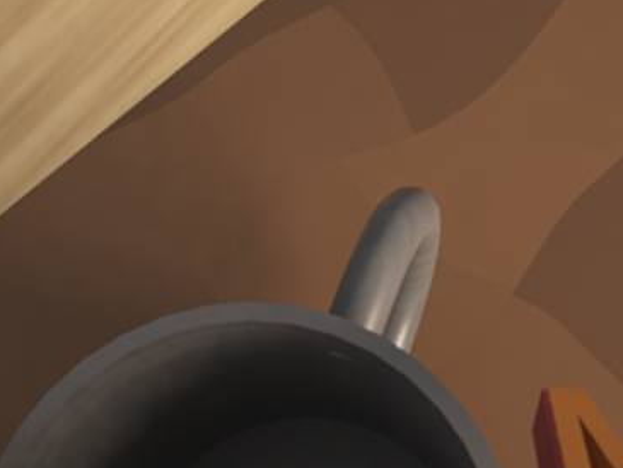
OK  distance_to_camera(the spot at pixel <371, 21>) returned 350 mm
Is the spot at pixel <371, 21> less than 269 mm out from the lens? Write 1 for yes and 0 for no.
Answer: 0
